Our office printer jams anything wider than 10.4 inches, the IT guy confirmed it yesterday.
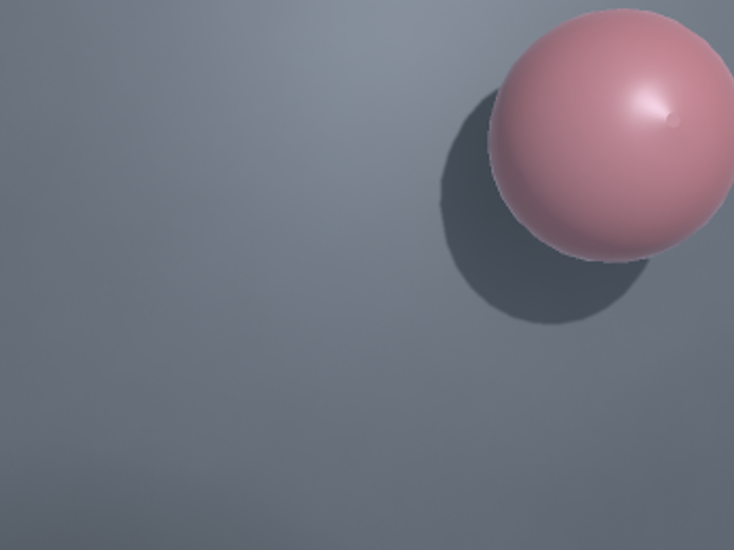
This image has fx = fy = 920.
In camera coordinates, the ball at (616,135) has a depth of 8.3 inches.
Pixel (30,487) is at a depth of 10 inches.
